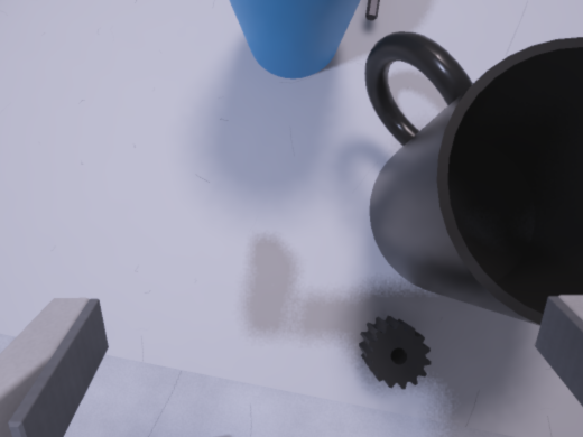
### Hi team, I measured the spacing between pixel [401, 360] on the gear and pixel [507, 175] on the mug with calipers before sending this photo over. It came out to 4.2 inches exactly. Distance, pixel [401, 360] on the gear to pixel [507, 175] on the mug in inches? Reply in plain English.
The distance from pixel [401, 360] on the gear to pixel [507, 175] on the mug is 4.2 inches.

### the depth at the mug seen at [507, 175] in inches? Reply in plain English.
The scene depth at the mug seen at [507, 175] is 8.9 inches.

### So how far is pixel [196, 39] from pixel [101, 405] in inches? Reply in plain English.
Straight-line distance, pixel [196, 39] to pixel [101, 405]: 7.9 inches.

